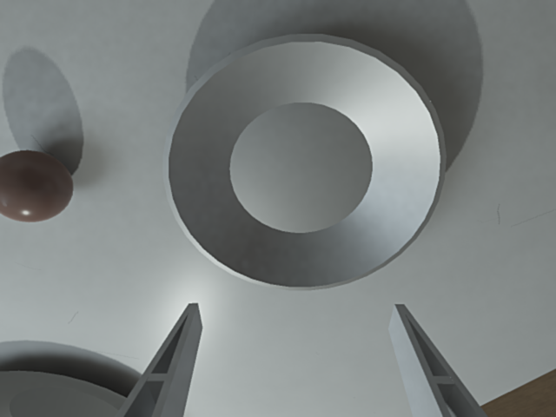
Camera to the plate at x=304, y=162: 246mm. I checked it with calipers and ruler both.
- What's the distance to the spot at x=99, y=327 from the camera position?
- 357mm
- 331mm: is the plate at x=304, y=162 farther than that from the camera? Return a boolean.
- false
